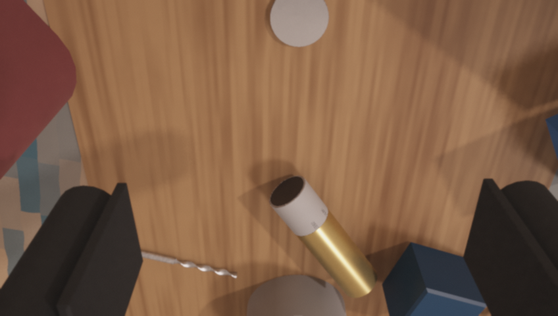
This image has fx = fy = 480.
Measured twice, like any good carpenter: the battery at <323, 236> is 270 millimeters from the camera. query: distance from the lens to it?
270 millimeters
